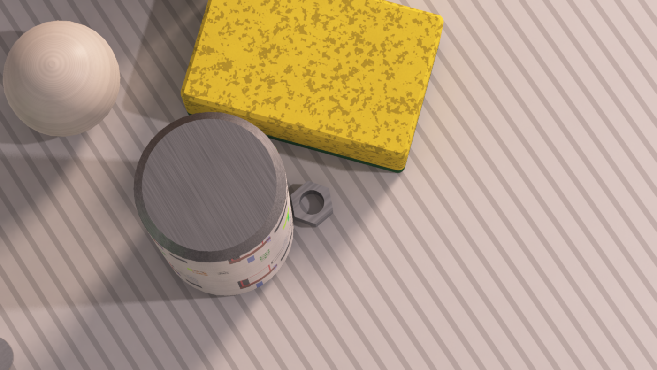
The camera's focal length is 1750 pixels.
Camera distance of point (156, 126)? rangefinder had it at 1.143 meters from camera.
1.143 meters
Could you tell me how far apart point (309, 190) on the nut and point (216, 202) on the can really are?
0.157 meters
